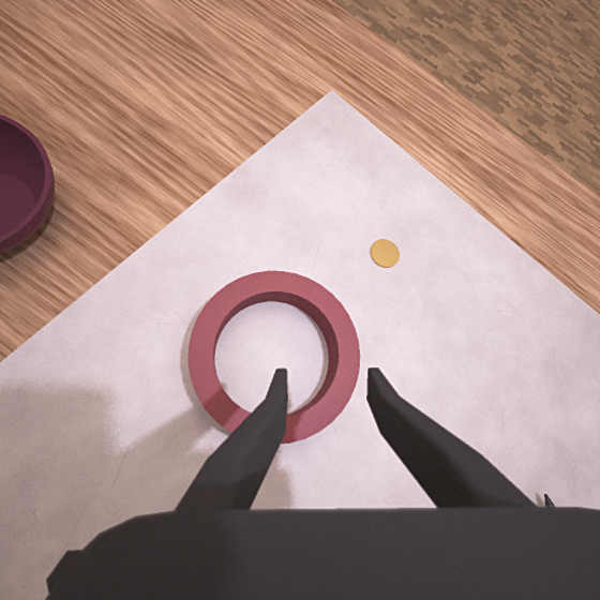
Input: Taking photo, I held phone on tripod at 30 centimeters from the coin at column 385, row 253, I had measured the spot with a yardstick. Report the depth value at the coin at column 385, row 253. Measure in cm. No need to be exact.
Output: 30 centimeters.
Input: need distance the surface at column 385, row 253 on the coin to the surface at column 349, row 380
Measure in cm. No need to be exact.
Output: 12 centimeters.
